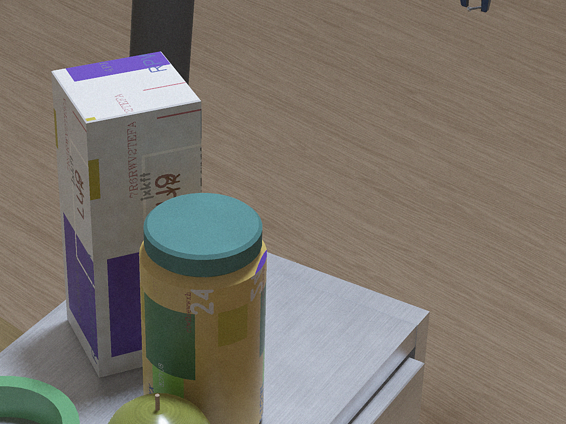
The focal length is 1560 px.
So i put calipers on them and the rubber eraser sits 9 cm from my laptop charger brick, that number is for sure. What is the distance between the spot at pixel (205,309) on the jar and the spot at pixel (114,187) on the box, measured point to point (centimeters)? 9.9 cm
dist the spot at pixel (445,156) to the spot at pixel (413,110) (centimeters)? 24.9 cm
